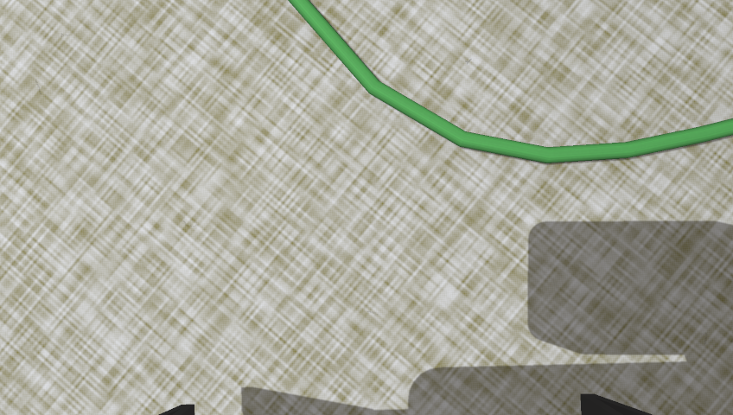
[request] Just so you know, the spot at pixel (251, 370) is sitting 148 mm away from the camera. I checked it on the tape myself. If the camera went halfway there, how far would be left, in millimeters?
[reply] That would be 74 mm.
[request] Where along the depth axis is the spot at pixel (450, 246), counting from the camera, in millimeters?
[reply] That's 147 mm.
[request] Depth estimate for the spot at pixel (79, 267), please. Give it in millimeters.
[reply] The camera is 151 mm from the spot at pixel (79, 267).
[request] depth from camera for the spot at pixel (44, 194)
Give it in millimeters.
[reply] The camera is 153 mm from the spot at pixel (44, 194).
